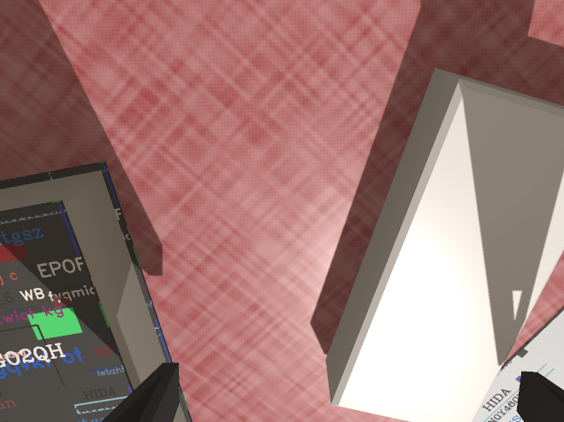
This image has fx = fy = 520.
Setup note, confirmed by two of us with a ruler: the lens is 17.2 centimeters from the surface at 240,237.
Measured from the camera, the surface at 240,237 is 17.2 centimeters away.
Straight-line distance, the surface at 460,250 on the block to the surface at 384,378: 4.8 centimeters.
